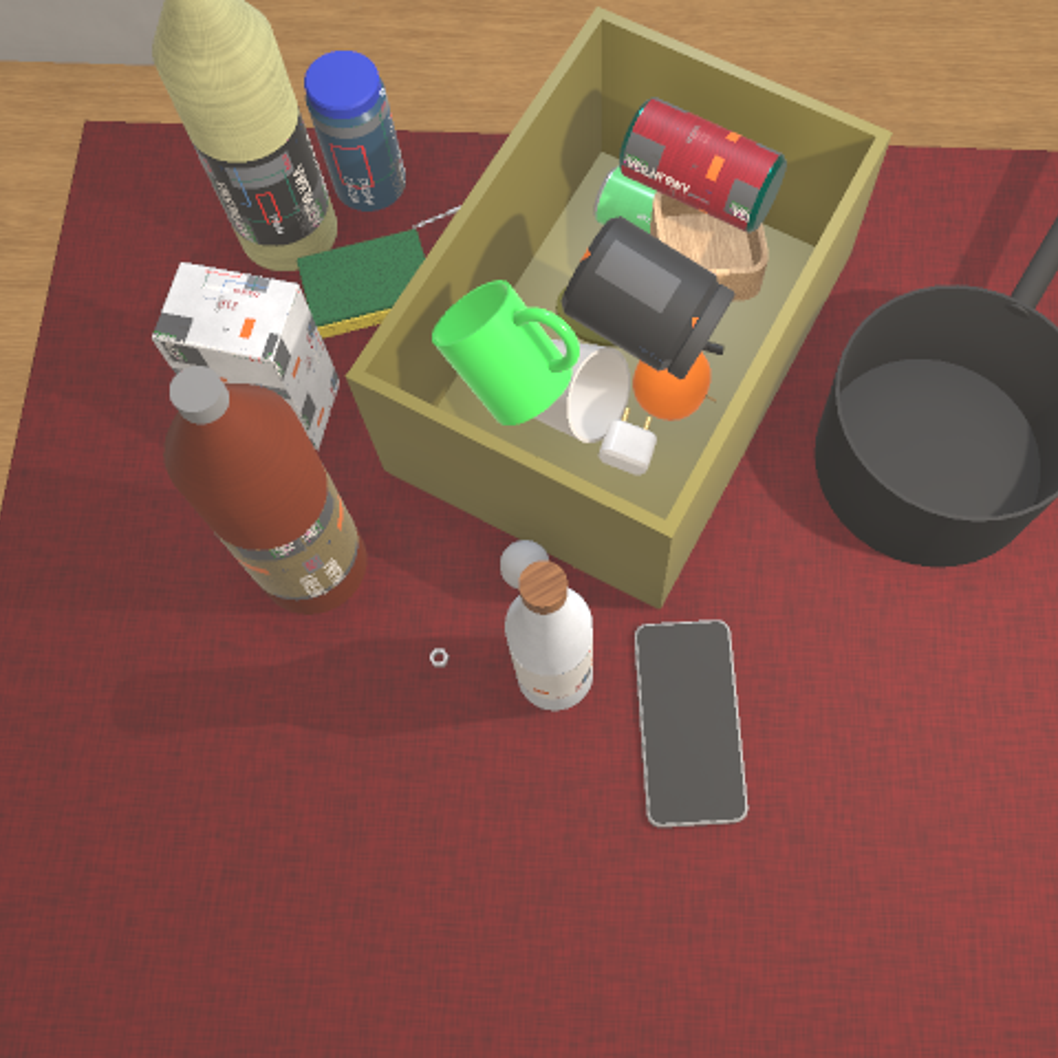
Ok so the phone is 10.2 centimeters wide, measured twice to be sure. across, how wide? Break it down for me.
True span ≈ 10.2 cm (from the question)
There's nothing to calculate: the width is 10.2 cm.
